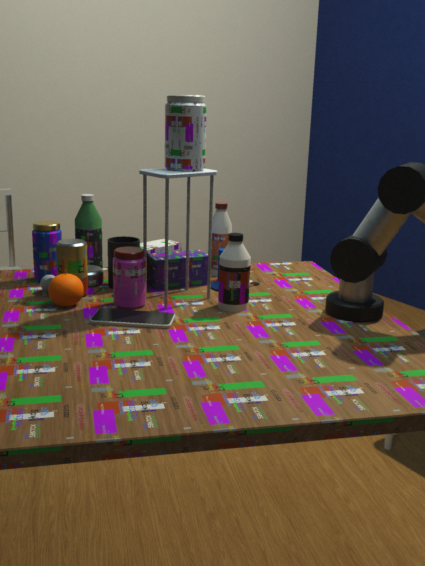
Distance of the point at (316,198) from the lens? 4.95 m
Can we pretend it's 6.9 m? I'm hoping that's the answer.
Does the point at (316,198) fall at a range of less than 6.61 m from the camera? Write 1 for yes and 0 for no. 1
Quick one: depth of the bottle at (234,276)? 1.34 m
